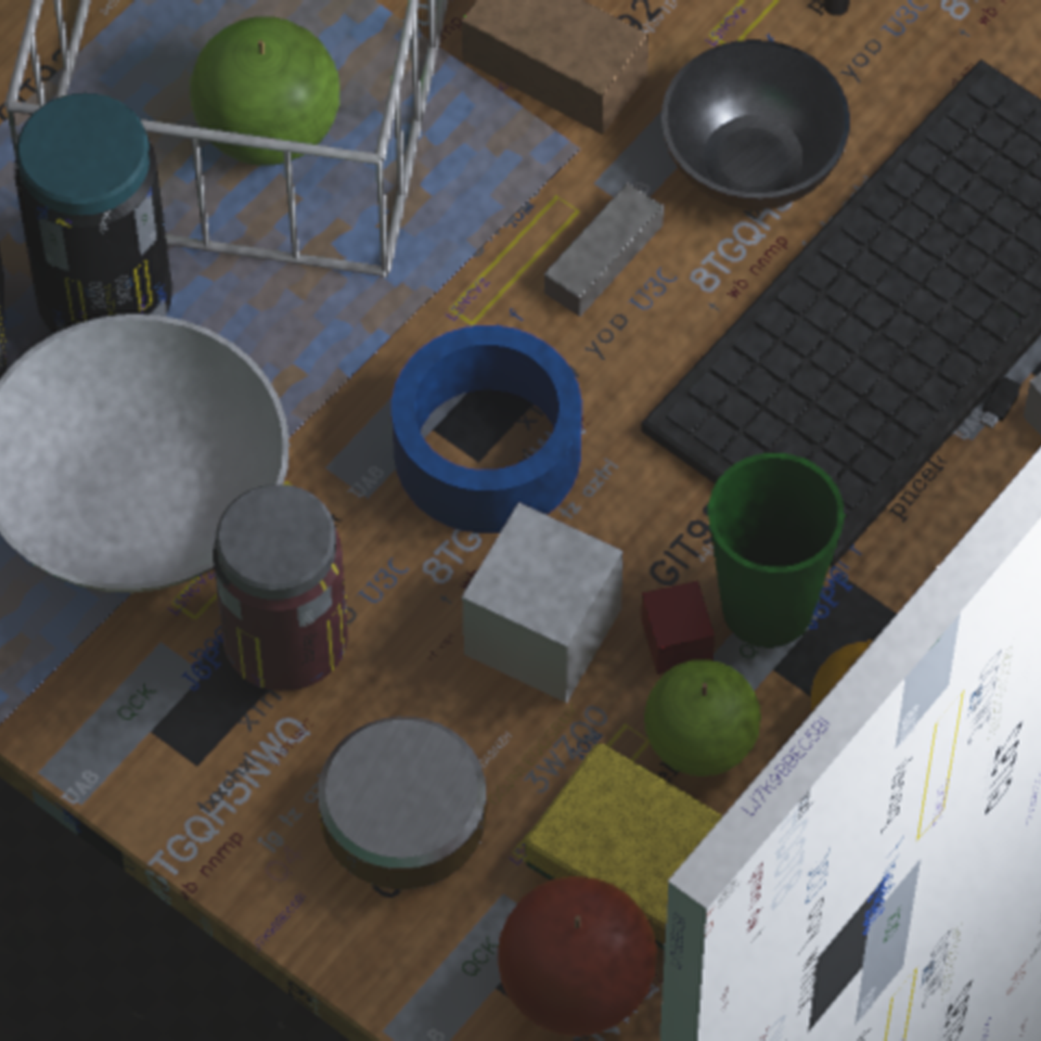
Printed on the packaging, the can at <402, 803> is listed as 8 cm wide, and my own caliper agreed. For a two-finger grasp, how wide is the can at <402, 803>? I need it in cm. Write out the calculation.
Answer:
Actual span = 8.0 cm (from the question)
So the width is 8.0 cm.
